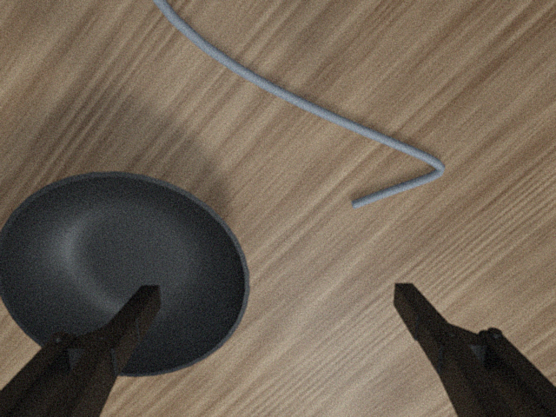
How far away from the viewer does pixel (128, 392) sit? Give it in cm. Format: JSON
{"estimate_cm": 30}
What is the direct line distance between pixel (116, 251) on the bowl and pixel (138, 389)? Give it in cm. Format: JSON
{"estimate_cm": 12.9}
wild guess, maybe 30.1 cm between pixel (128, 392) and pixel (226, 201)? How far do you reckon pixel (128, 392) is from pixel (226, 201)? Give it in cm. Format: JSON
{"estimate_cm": 18.4}
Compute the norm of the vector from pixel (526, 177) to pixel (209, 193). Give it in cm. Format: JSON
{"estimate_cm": 21.1}
